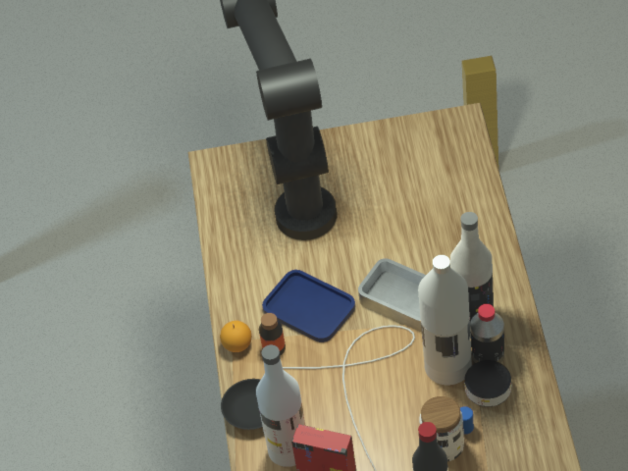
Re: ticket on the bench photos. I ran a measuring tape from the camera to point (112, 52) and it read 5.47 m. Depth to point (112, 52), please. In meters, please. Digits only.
5.47
